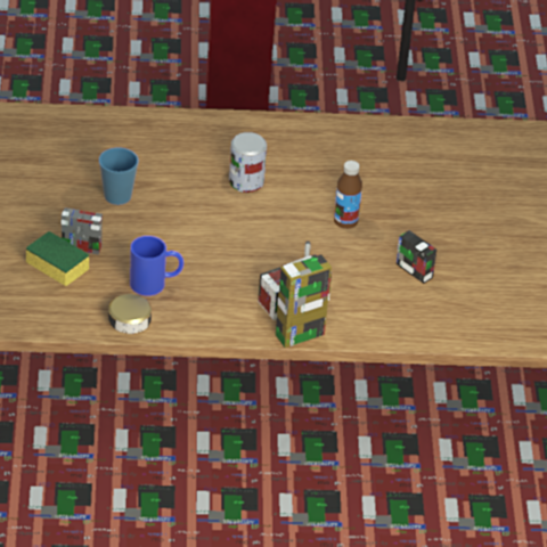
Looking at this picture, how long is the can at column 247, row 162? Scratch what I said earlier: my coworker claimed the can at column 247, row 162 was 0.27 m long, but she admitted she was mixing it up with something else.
0.12 m
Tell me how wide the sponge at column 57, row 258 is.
0.08 m
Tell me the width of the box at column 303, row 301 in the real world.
0.1 m
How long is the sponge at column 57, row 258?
0.12 m
